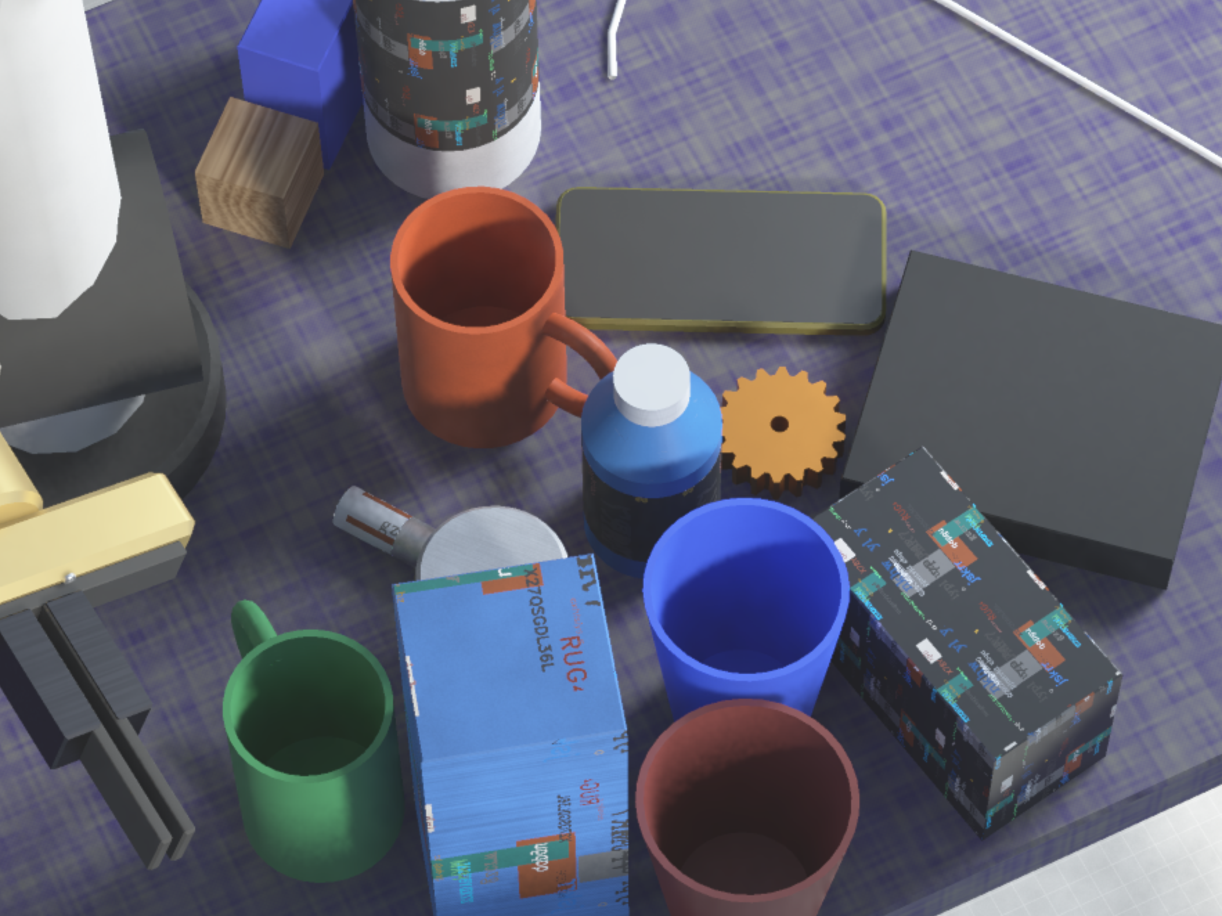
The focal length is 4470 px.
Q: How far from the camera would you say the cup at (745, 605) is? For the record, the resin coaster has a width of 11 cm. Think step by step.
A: True size ~ 7.8 cm
Edge pixels: (647, 612), (848, 604)
Size in pixels = sqrt((848 - 647)**2 + (612 - 604)**2) = 201 px
Depth = focal length * true size / size in pixels = 4470 * 7.8 / 201 = 173.5 cm
